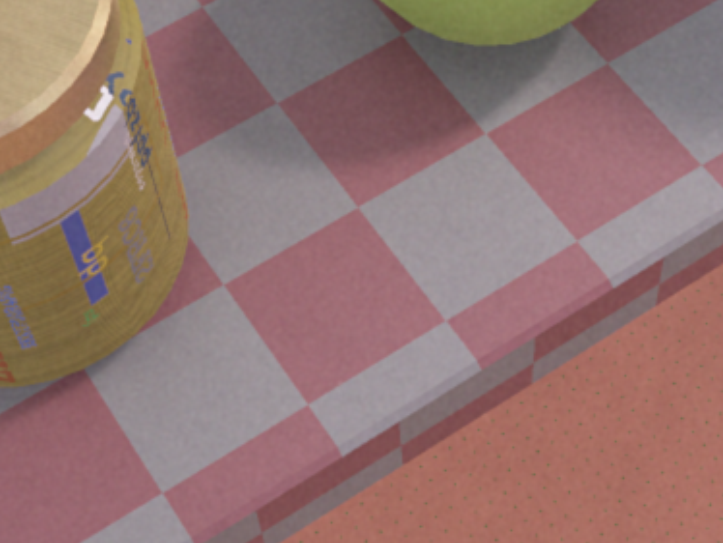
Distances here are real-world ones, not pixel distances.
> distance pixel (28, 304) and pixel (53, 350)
0.9 in
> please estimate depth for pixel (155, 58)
18.8 in
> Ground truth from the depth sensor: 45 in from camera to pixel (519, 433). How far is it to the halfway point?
22.5 in
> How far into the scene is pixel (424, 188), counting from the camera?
17.8 in
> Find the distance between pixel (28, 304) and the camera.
15.4 in
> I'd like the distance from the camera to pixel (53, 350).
16.2 in
